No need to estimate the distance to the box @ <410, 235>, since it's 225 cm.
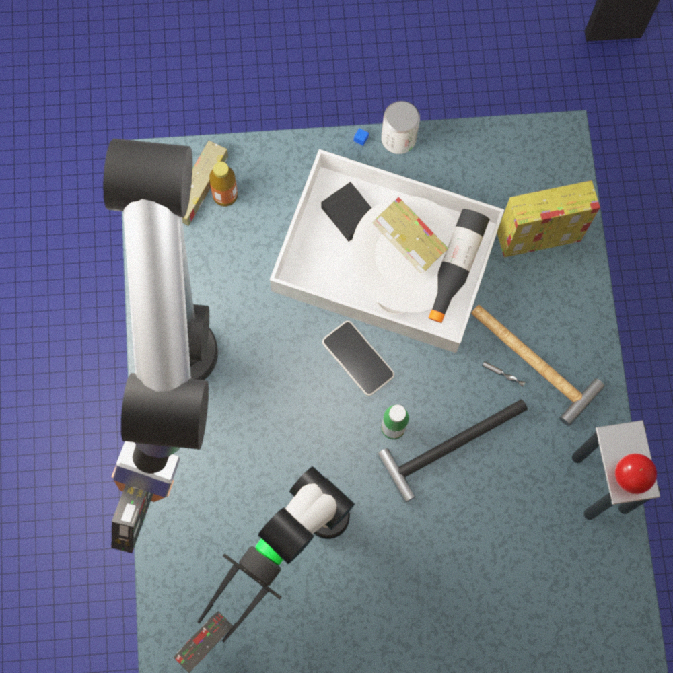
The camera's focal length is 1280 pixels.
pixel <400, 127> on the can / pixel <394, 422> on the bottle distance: 55 cm.
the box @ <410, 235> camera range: 225 cm.
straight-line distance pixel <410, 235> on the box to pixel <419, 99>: 110 cm.
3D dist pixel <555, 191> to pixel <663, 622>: 119 cm.
